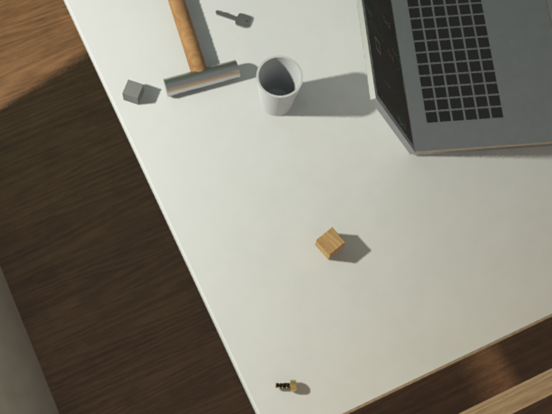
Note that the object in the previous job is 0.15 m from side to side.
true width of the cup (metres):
0.06
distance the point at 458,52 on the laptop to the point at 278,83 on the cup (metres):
0.27
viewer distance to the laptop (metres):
1.47
